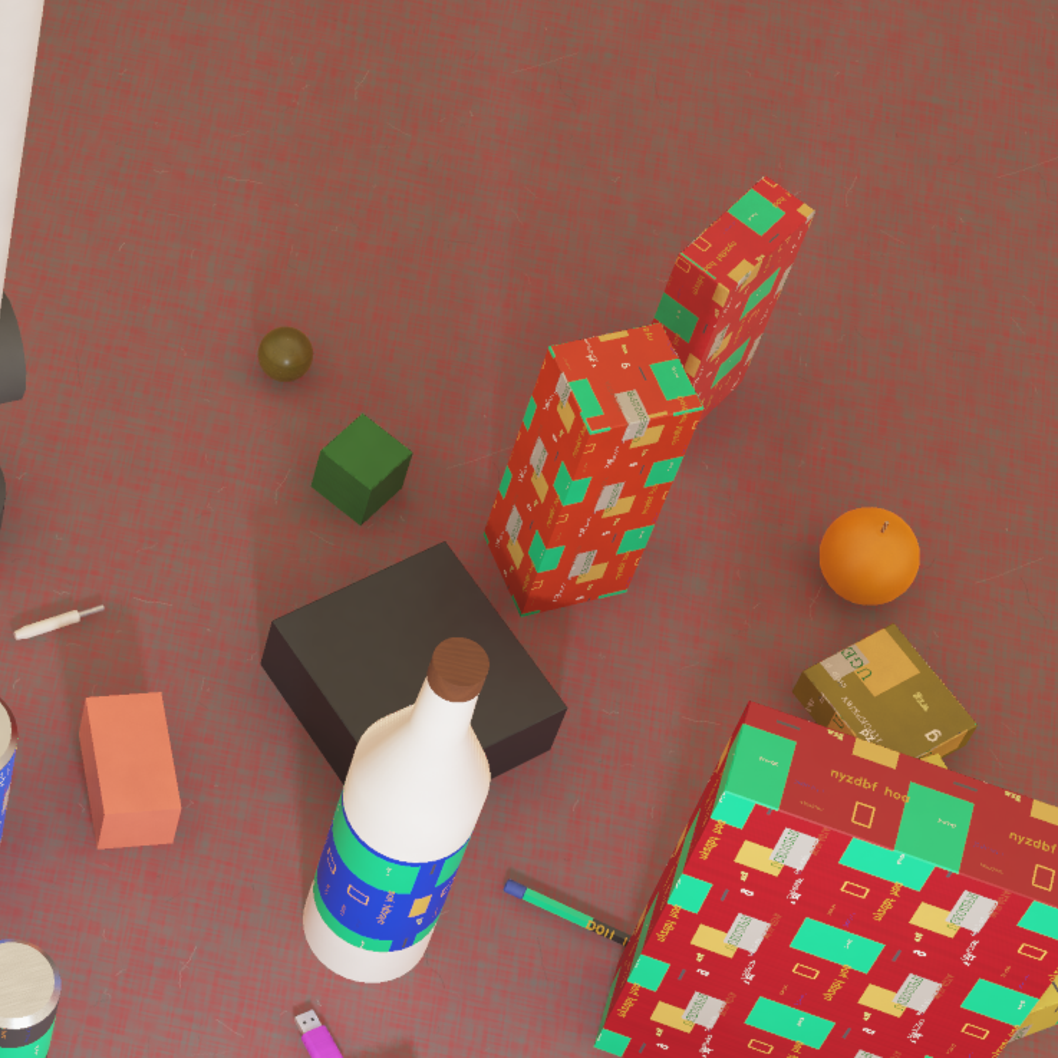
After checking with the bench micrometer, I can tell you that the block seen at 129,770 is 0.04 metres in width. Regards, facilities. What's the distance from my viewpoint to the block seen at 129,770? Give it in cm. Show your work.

Real size: about 4.0 cm (from the question)
Endpoints: (87, 777), (173, 763)
Apparent size = sqrt((173 - 87)^2 + (777 - 763)^2) = 87 px
Focal length: about 3480 px
Depth = focal length * real size / apparent size = 3480 * 4.0 / 87 = 160.0 cm
